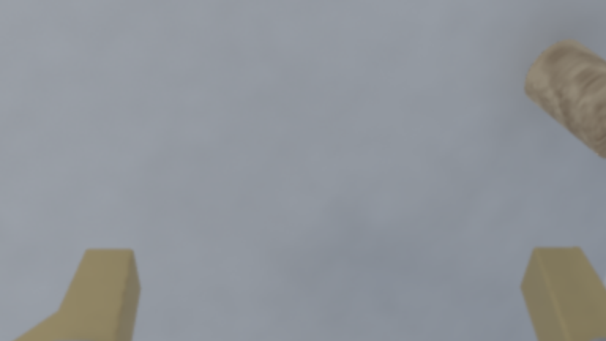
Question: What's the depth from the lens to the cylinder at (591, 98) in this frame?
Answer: 0.295 m

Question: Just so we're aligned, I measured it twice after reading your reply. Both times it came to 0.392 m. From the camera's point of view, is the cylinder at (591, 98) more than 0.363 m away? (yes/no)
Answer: yes

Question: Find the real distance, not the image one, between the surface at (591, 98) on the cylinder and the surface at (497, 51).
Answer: 0.055 m

